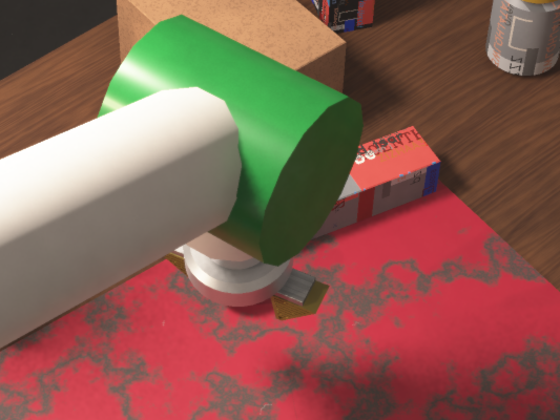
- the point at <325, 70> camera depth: 123.2 cm.
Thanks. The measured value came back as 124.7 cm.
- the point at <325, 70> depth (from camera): 124.7 cm.
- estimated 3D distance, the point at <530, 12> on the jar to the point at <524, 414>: 34.1 cm.
